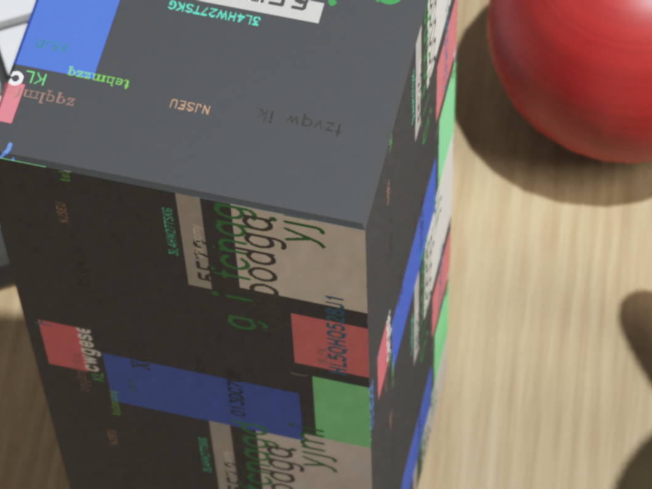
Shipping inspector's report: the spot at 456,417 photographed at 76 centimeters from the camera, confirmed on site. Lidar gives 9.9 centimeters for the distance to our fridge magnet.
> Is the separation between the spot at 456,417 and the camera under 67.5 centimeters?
no
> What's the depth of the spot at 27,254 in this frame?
56.5 centimeters
